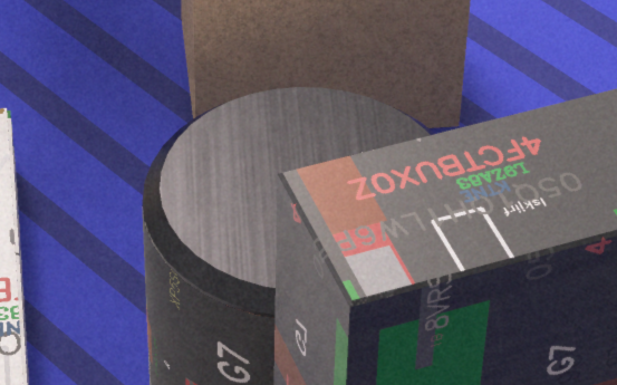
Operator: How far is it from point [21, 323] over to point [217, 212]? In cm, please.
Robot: 11.4 centimeters
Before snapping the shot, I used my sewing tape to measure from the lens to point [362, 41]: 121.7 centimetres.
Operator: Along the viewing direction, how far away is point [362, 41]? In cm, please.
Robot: 121.7 centimeters
